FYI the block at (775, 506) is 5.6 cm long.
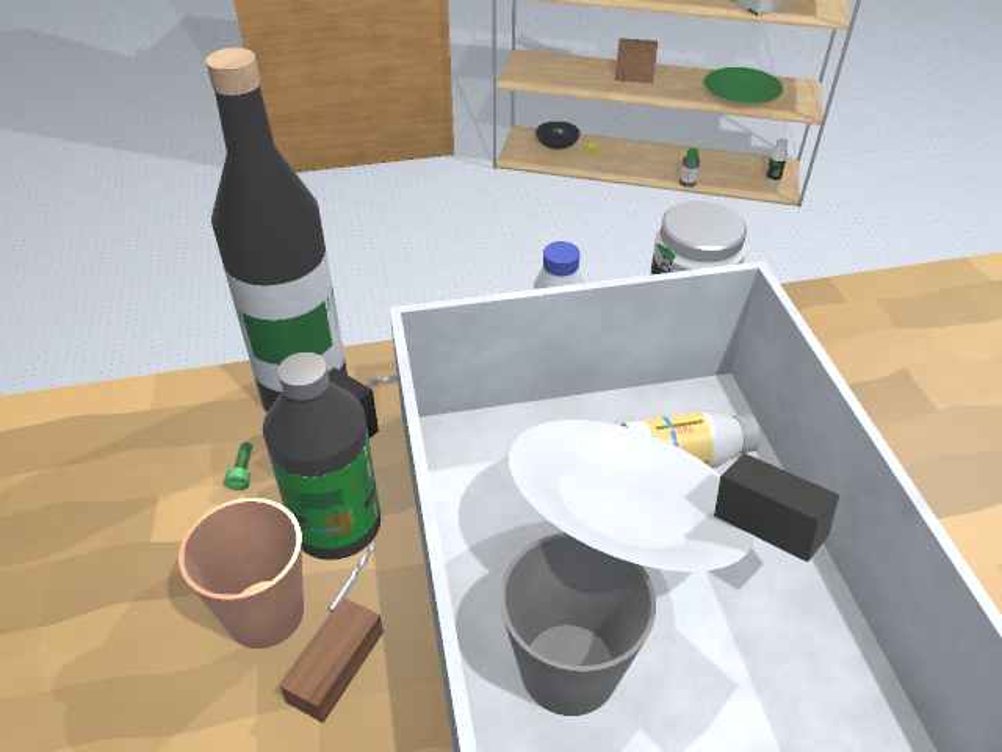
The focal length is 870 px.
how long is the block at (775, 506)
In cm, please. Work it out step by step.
Physical size ≈ 5.6 cm (your figure)
Answer: 5.6 cm
